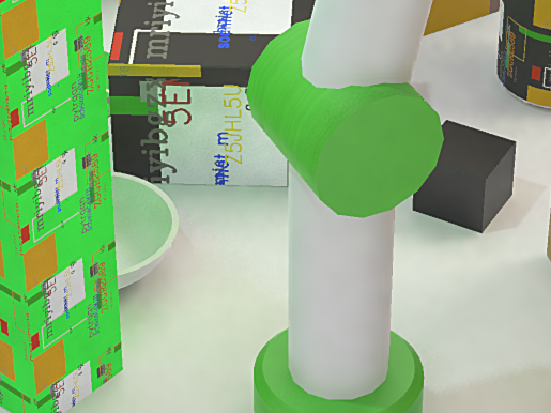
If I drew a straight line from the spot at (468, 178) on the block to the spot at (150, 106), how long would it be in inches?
6.1 inches
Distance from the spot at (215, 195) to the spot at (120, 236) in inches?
2.3 inches
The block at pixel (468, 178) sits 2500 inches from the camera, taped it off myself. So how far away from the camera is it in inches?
I think there's been a mix-up: it looks like 42 inches, not 2500 inches.
